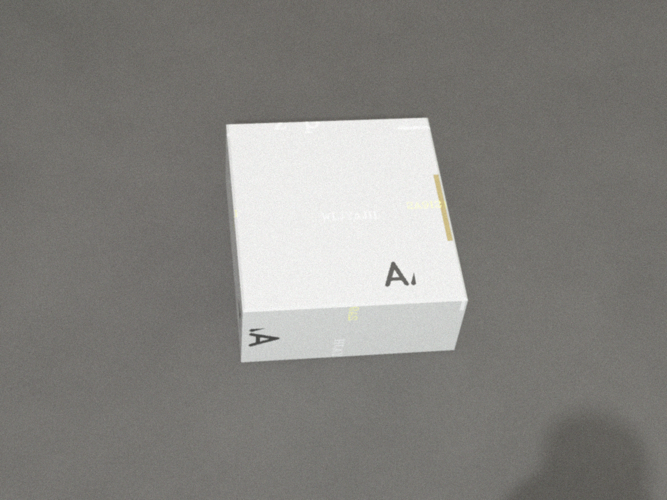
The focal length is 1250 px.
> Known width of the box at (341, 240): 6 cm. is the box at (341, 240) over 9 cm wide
No.
